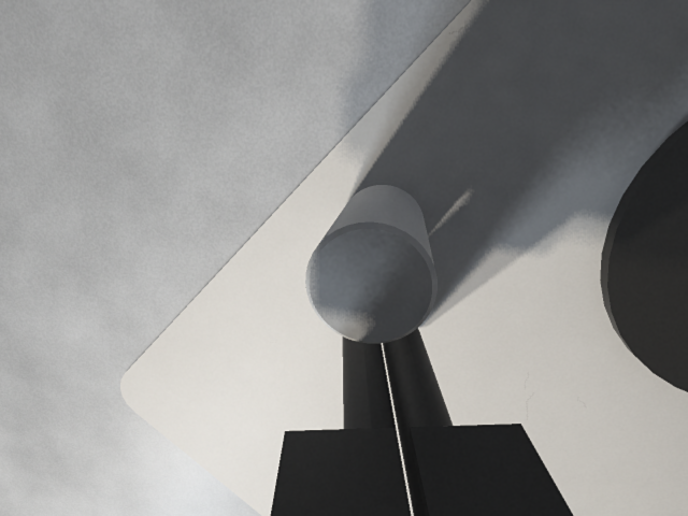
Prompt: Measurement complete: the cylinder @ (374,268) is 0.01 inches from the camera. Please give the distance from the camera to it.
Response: It looks closer to 2.6 inches, so I'd double-check that 0.01 inches.

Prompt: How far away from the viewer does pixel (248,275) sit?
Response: 4.7 inches

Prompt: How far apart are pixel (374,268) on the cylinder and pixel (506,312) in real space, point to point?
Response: 2.5 inches

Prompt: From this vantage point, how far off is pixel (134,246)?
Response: 4.9 inches

